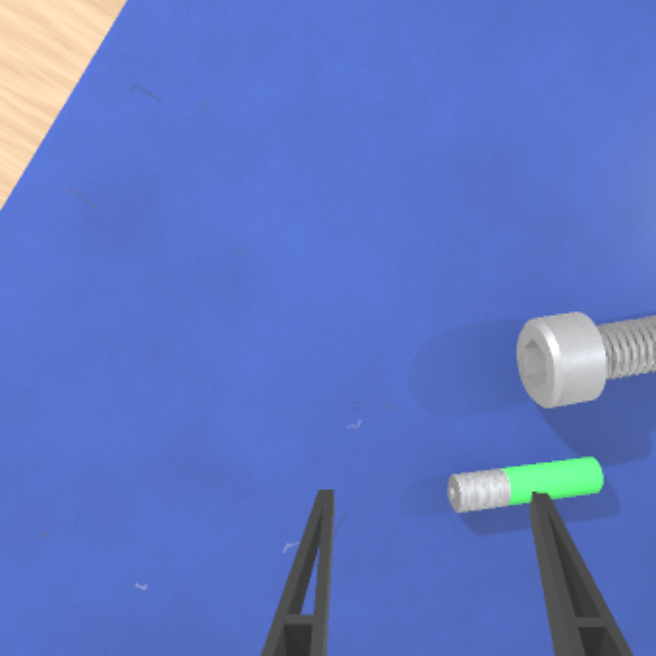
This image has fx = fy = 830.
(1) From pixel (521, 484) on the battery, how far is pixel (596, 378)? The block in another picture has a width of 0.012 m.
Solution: 0.04 m
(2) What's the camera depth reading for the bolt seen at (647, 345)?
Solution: 0.22 m
